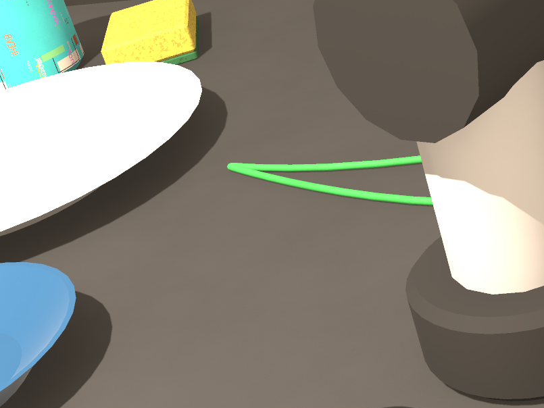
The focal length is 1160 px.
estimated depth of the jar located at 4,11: 34.5 inches.
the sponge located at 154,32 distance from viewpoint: 33.4 inches.
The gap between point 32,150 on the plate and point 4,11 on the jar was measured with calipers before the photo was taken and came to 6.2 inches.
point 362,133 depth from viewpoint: 25.4 inches.
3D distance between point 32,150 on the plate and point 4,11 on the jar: 6.2 inches.
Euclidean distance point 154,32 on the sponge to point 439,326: 20 inches.
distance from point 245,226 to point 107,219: 3.8 inches.
